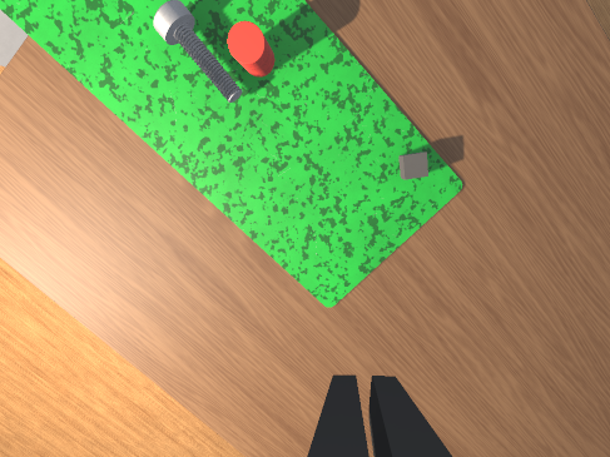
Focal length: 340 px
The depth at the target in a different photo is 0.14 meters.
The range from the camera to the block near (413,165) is 0.385 meters.
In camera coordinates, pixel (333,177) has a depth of 0.421 meters.
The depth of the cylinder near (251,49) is 0.346 meters.
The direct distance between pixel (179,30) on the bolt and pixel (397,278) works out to 0.366 meters.
